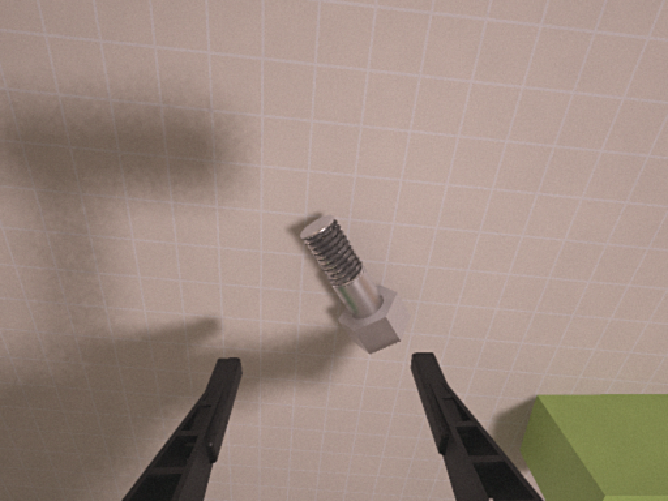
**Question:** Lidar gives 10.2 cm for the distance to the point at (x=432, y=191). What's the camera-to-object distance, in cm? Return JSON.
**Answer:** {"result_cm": 10.2}

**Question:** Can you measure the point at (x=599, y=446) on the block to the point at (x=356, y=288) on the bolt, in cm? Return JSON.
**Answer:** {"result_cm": 10.4}

